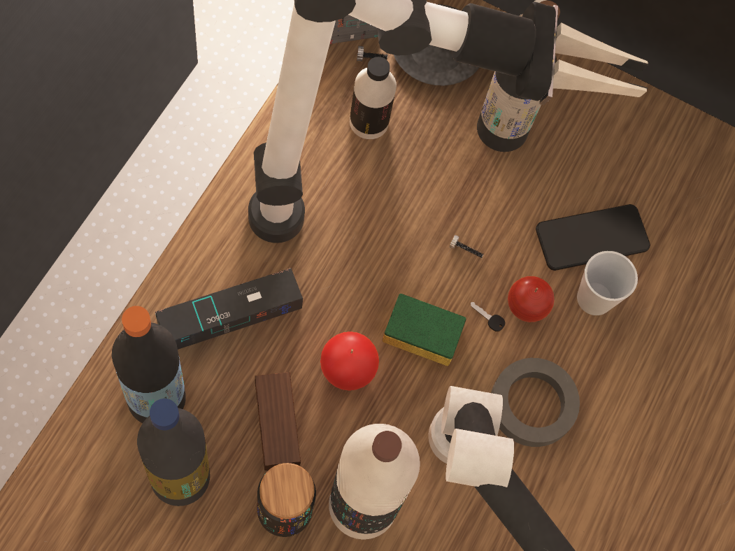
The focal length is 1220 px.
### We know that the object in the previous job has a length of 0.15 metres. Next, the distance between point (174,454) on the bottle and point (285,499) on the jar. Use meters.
0.16 metres

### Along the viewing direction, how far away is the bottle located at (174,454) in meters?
1.35 metres

